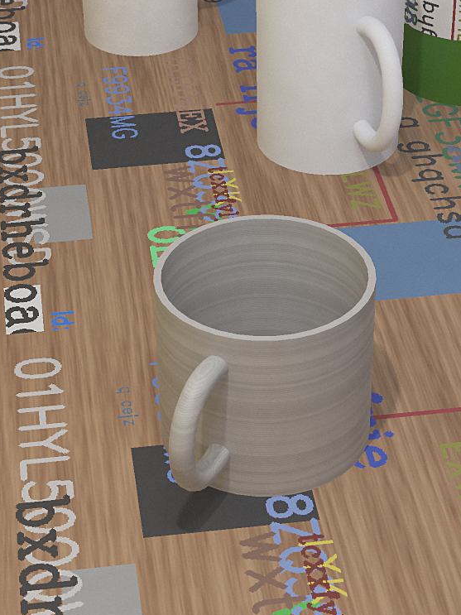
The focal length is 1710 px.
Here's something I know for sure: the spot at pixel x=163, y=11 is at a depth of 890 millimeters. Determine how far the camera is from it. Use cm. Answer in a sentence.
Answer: You said it's 89 centimeters.
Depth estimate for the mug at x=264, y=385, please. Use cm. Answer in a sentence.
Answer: That's 59 centimeters.
